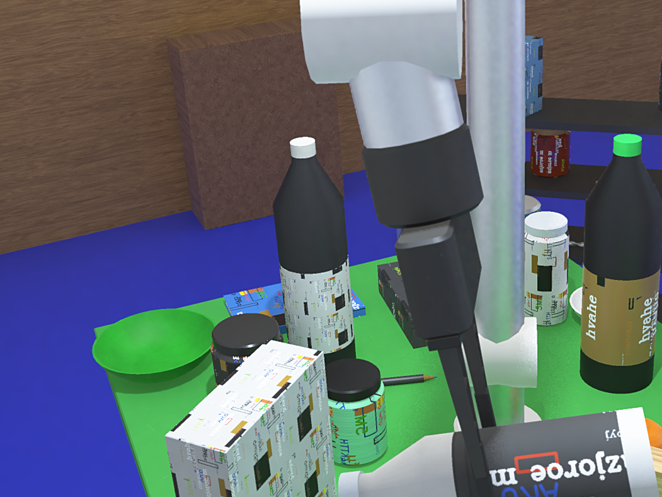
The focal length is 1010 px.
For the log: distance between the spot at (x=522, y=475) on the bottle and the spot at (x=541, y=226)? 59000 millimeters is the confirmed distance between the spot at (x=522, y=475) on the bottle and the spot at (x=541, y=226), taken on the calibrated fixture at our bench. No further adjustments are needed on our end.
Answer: 59000 millimeters can't be right. It looks like about 754 millimeters.
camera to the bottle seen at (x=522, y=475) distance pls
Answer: 596 millimeters
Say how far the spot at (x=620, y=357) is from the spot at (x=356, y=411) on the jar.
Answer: 336 millimeters
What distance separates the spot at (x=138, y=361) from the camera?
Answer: 1369 millimeters
